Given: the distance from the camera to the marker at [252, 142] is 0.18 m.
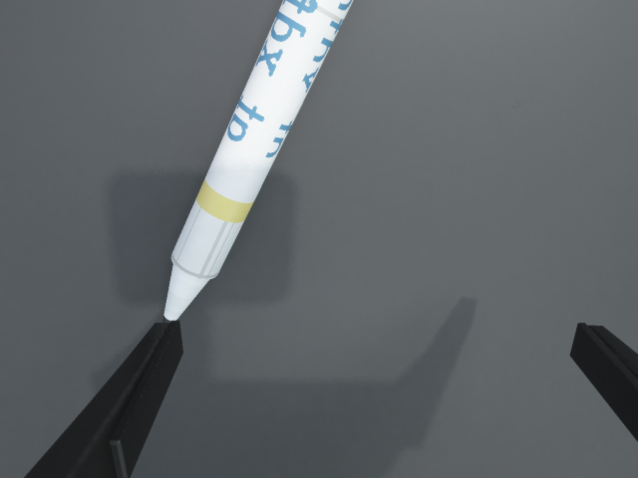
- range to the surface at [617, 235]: 0.218 m
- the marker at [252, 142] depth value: 0.18 m
